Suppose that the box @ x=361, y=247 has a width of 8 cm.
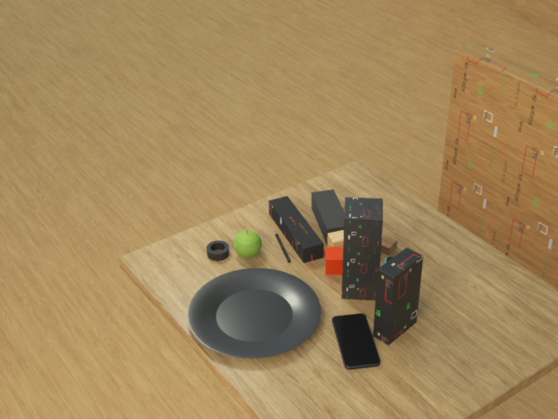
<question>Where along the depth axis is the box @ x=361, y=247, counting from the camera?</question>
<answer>The camera is 179 cm from the box @ x=361, y=247.</answer>
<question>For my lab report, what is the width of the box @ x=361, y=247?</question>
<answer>You said it's 8 cm.</answer>
